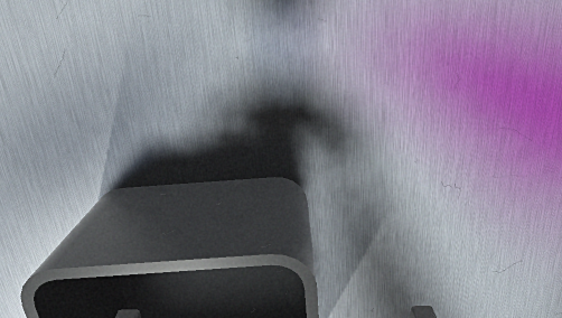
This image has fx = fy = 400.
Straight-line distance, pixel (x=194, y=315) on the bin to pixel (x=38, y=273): 10 cm.
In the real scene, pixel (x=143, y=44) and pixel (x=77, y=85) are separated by 3 cm, point to point.
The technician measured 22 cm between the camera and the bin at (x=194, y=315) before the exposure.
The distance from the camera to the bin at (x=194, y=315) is 22 cm.
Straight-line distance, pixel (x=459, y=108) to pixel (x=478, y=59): 2 cm.
